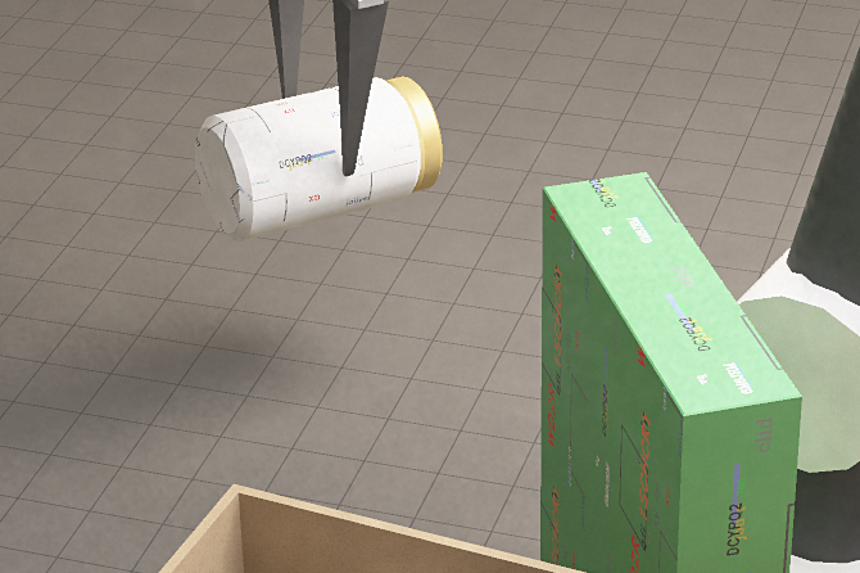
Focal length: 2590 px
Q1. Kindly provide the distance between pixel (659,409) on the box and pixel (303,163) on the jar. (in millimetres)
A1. 427 millimeters

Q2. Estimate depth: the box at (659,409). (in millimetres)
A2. 1159 millimeters

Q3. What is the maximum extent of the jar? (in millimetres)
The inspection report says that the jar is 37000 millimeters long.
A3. It looks closer to 149 millimeters, so I'd double-check that 37000 millimeters.

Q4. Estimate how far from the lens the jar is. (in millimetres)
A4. 1530 millimeters

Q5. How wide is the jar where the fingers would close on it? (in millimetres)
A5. 75 millimeters

